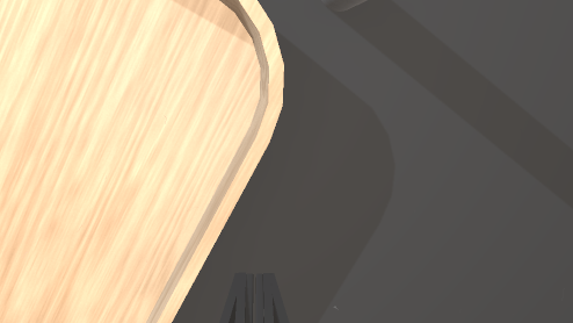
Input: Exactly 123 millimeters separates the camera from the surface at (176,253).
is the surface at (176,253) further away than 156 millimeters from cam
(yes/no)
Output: No
